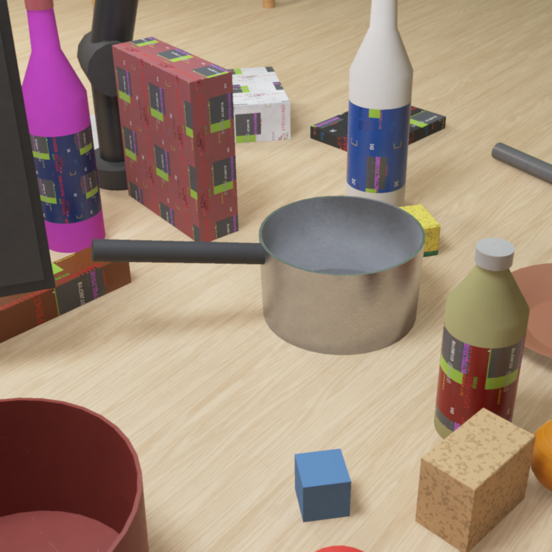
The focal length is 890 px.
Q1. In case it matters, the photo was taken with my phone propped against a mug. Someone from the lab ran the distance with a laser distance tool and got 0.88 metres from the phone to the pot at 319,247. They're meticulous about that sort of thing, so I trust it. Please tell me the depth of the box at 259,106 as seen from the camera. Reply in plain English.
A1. 1.157 metres.

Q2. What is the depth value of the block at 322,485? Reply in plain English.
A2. It's 0.597 metres away.

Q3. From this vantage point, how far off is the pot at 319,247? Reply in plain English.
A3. That's given as 0.88 metres.

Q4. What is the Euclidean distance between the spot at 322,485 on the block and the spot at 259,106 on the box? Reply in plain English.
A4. 0.669 metres

